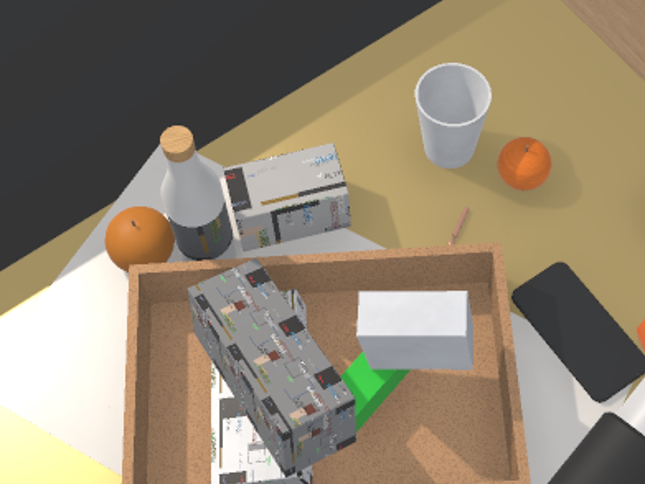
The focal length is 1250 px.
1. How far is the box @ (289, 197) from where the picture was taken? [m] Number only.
1.3
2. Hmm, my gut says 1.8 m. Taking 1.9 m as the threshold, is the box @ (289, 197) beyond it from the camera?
no
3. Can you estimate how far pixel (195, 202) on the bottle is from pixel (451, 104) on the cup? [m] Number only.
0.3
